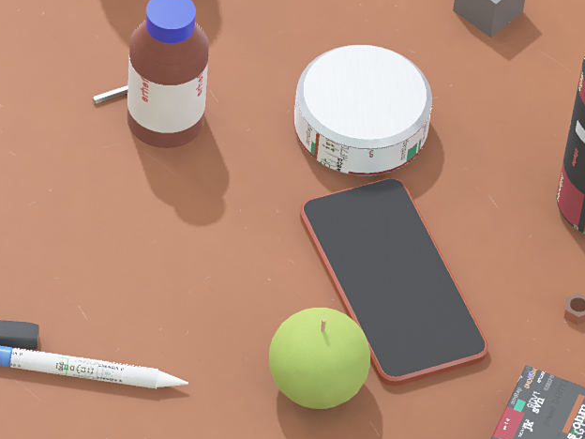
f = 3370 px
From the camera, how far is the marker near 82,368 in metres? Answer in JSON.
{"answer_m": 1.99}
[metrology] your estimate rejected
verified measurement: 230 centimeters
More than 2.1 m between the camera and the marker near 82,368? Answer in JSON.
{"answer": true}
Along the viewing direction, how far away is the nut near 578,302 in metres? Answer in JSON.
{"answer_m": 2.37}
